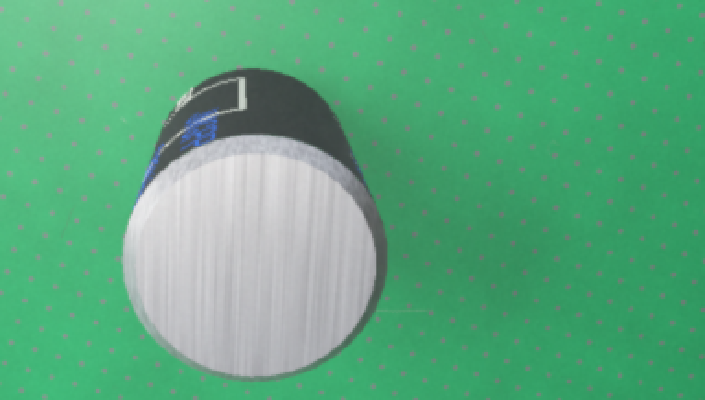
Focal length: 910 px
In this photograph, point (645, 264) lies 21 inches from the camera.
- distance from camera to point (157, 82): 18 inches
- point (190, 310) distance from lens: 14 inches
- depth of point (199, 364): 14 inches
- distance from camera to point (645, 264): 21 inches
